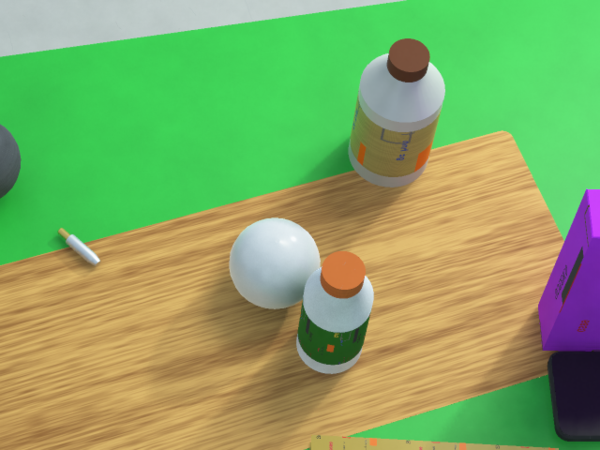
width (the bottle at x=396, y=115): 62 mm
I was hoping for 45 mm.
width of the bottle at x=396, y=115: 62 mm
